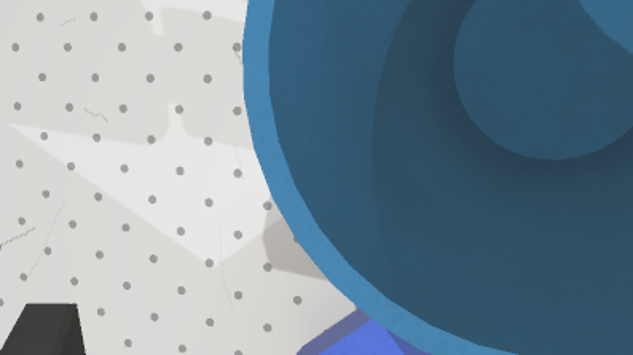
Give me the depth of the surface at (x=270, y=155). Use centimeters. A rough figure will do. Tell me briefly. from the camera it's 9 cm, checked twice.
9 cm, going by the figure you gave.
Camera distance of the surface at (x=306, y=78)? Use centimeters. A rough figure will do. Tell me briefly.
It's 10 cm away.
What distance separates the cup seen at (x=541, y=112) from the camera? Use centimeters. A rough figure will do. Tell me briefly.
The camera is 17 cm from the cup seen at (x=541, y=112).
